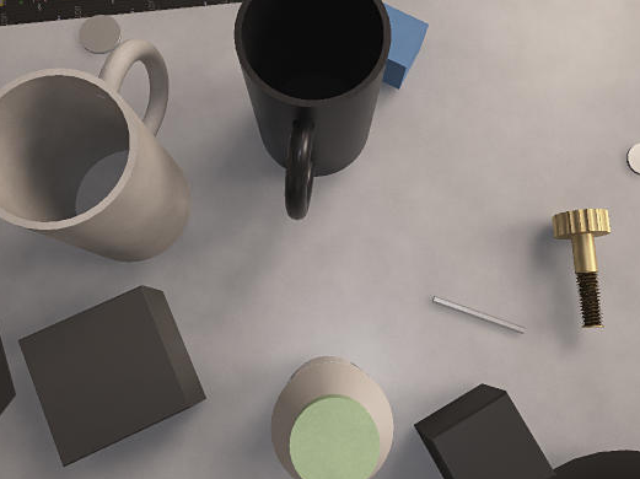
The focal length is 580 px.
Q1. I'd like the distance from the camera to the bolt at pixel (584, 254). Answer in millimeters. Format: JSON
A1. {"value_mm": 308}

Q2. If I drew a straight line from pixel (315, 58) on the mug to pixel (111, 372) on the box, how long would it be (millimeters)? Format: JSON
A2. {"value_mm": 197}

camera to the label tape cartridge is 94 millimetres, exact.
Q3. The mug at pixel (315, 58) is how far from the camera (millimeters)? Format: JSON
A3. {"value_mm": 322}

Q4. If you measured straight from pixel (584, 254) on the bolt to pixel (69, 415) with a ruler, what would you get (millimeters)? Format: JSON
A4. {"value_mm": 273}

